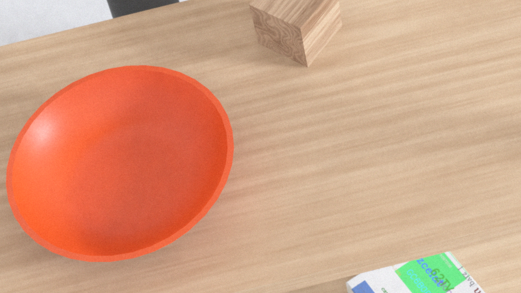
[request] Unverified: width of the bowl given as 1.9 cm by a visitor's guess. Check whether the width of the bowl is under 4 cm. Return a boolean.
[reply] False
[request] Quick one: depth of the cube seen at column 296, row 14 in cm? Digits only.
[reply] 53.5
